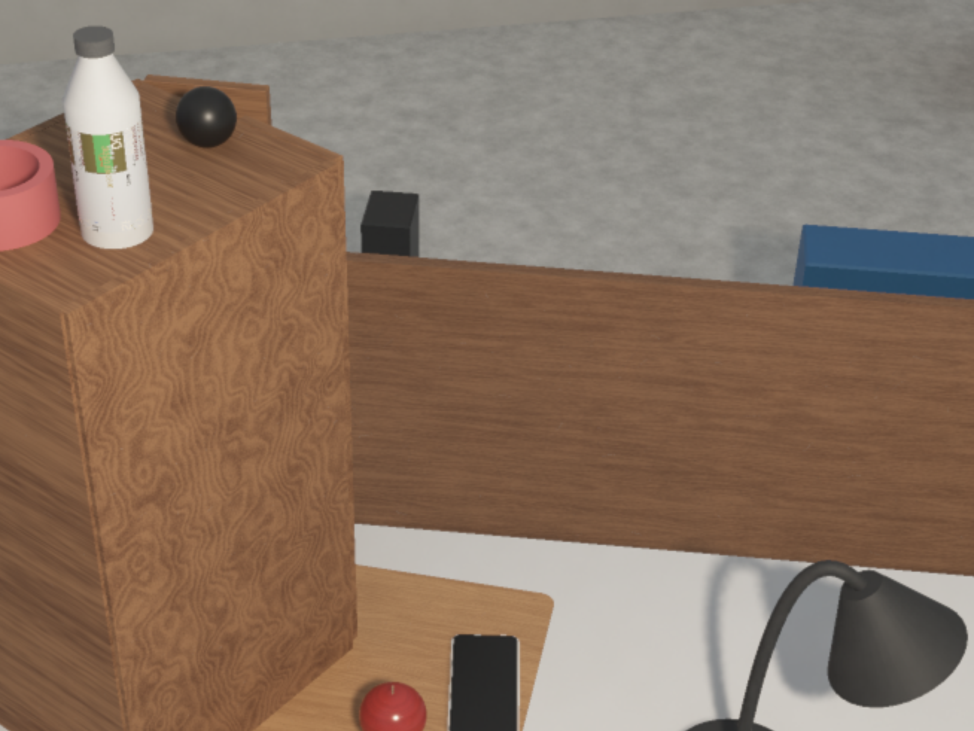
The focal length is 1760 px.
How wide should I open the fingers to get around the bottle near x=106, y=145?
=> roughly 6 cm
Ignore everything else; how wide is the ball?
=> Roughly 5 cm.
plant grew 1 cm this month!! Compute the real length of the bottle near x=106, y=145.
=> Roughly 18 cm at its longest.
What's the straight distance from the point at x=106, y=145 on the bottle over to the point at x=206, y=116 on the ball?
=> 17 cm
